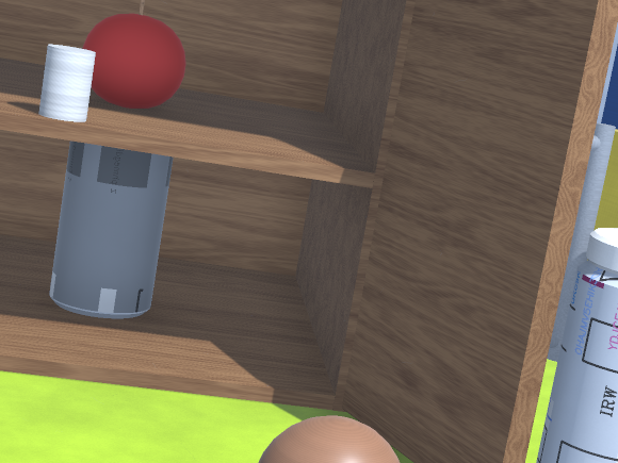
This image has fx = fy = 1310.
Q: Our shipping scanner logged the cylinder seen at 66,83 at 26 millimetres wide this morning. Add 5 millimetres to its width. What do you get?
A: That comes to 31 millimetres.
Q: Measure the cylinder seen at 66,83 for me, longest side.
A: It's 43 millimetres long.
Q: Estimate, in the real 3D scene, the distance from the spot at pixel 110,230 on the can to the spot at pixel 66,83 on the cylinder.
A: Straight line: 145 millimetres.
